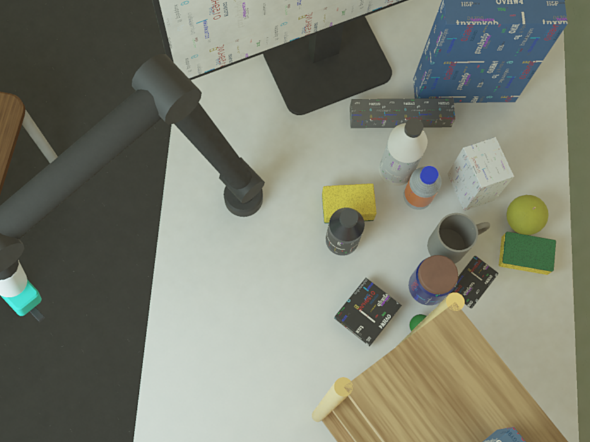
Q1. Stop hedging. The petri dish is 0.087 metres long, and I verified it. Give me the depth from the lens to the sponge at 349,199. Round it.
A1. I'd estimate 1.5 metres.

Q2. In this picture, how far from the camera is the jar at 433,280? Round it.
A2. 1.4 metres from the camera.

